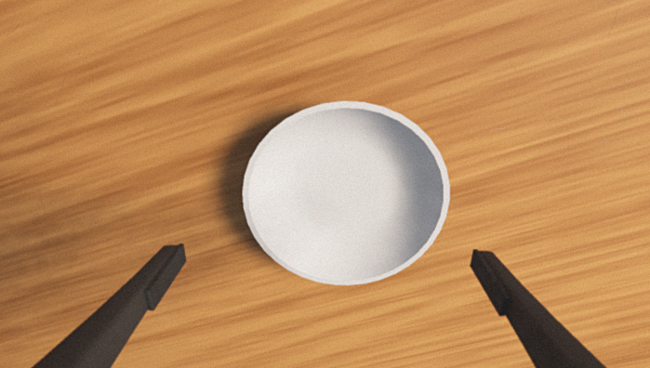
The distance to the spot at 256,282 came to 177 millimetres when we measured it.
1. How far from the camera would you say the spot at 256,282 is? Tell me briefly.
177 millimetres.
